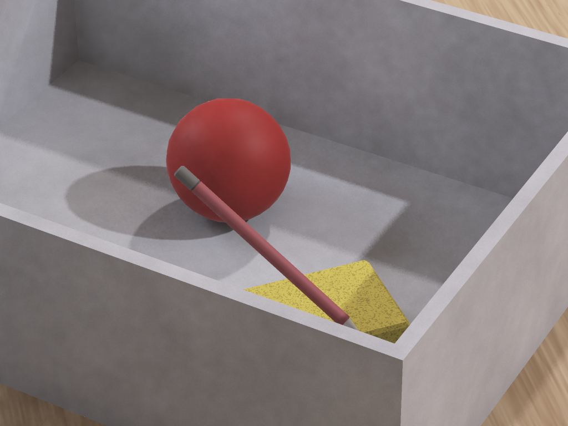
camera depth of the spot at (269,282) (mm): 1235
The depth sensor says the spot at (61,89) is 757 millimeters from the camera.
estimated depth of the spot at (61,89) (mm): 757
